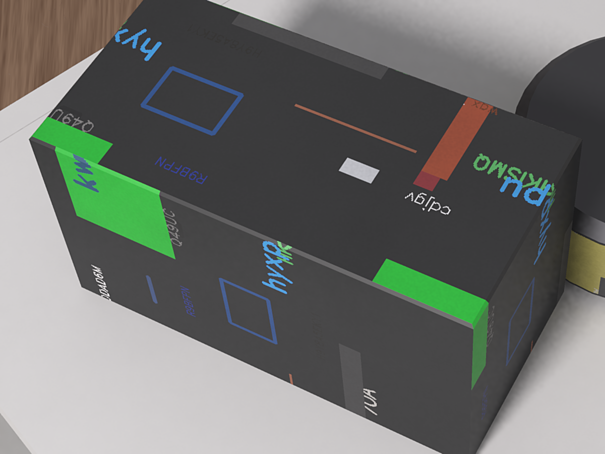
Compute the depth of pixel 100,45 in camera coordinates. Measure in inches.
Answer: 46.6 inches.
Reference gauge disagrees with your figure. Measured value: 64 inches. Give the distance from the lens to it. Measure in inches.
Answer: 64 inches.
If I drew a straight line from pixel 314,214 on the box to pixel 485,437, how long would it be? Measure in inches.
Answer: 4.9 inches.
